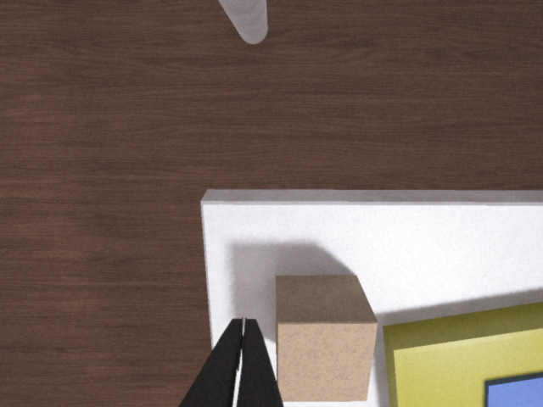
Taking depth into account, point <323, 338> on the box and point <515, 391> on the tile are 20 centimetres apart.
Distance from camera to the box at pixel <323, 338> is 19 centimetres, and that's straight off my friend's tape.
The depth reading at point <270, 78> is 103 centimetres.
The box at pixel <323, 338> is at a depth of 19 centimetres.
